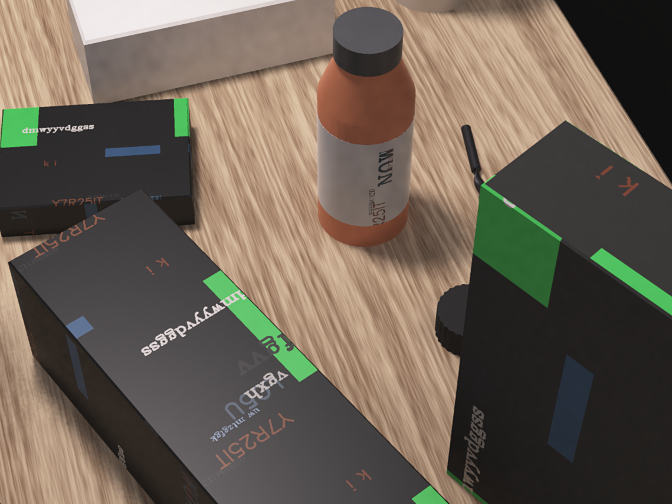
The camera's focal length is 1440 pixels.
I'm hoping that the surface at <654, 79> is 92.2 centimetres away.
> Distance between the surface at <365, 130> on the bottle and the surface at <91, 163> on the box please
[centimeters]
~14.6 cm
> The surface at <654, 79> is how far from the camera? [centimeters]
~137.5 cm
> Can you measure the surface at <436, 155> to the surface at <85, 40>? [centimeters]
~18.4 cm
